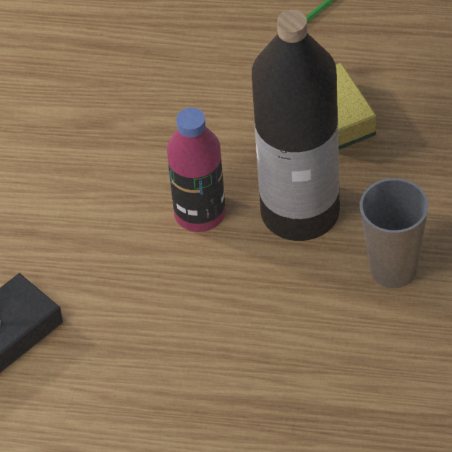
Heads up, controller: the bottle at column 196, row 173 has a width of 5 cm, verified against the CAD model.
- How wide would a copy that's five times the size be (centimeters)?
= 25
